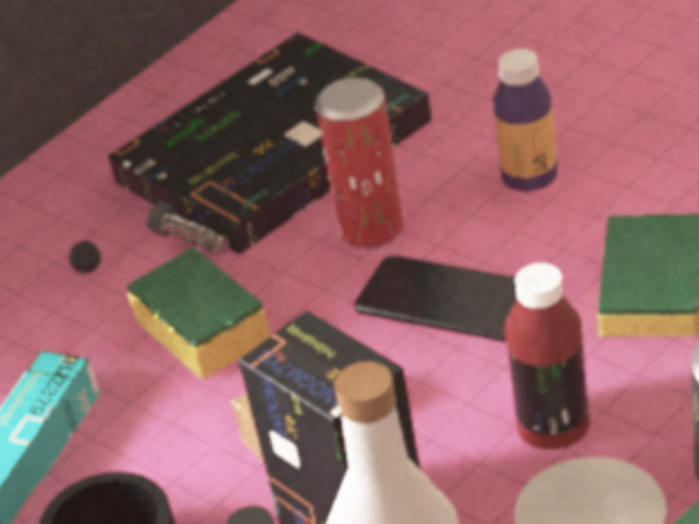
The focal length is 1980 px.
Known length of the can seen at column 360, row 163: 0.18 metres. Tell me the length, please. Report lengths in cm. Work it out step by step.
Actual size = 18.0 cm (as stated)
No estimate is needed, so the answer is 18.0 cm.
